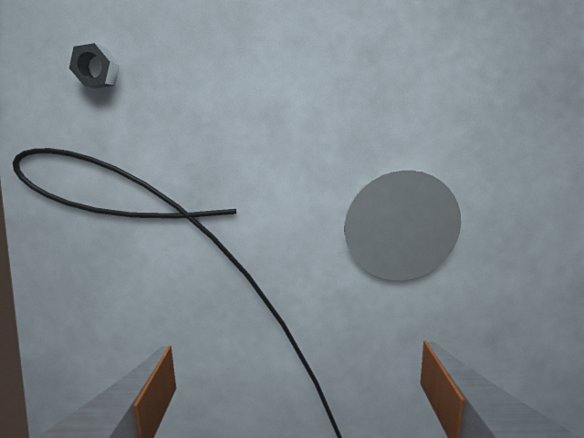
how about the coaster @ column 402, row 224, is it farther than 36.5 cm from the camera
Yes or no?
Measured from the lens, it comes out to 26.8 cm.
no
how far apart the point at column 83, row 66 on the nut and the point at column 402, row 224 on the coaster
26.1 cm
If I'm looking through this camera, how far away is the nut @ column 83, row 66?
24 cm
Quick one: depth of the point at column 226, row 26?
23.7 cm
